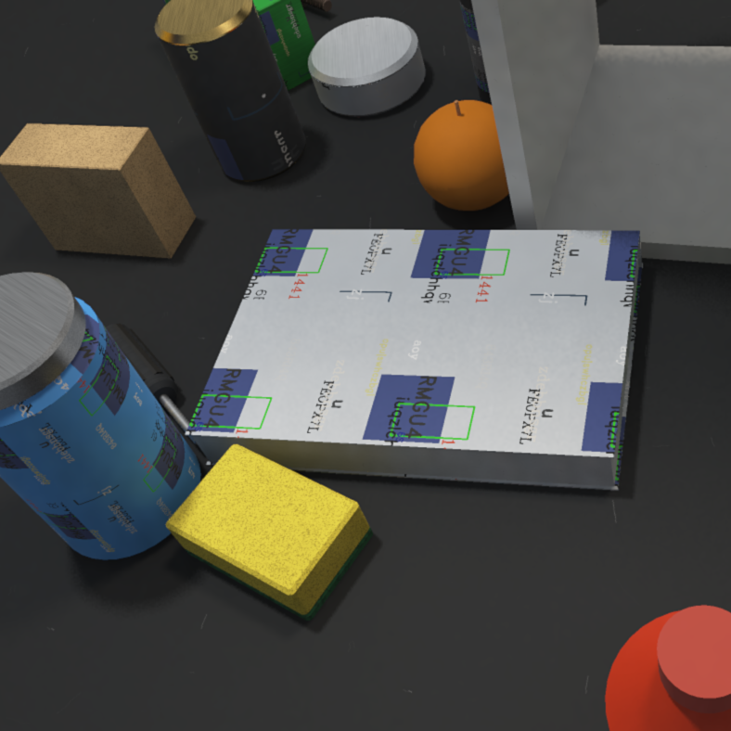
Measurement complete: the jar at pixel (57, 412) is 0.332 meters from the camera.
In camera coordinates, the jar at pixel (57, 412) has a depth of 0.332 meters.
